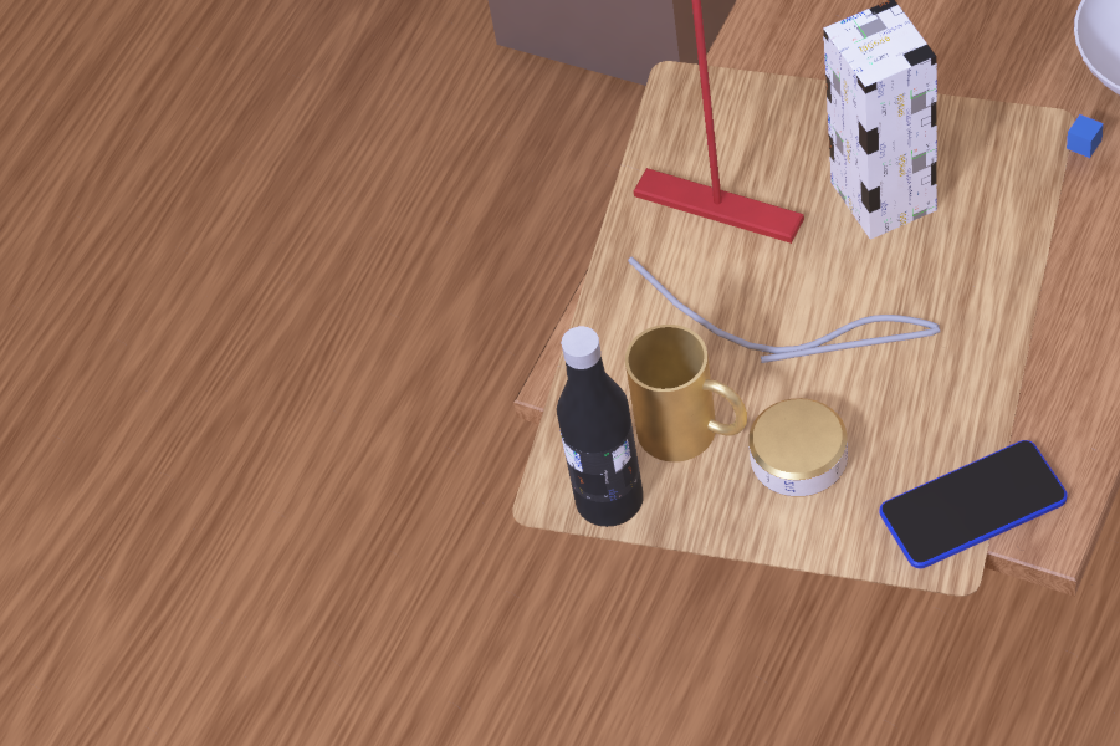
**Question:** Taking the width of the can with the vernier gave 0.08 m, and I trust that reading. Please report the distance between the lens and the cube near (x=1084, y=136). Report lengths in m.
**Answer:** 2.4

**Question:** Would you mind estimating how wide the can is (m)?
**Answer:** 0.08

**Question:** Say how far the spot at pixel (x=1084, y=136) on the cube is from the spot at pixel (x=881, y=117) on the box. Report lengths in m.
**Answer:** 0.24

